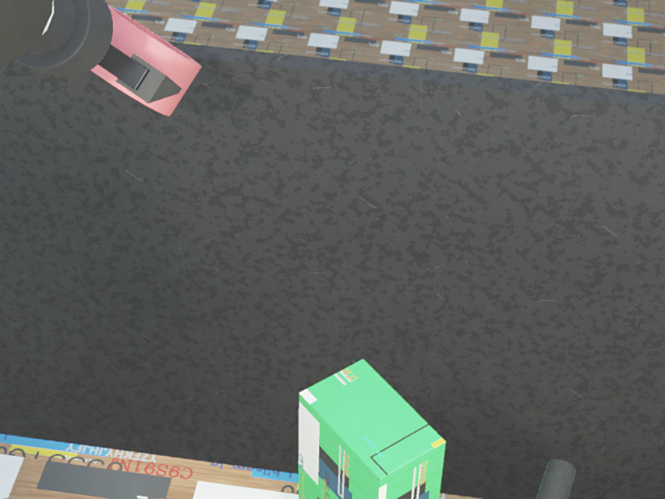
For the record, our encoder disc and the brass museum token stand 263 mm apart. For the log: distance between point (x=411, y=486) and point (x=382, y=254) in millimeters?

I get 400 mm.

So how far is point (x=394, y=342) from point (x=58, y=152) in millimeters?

It's about 401 mm.

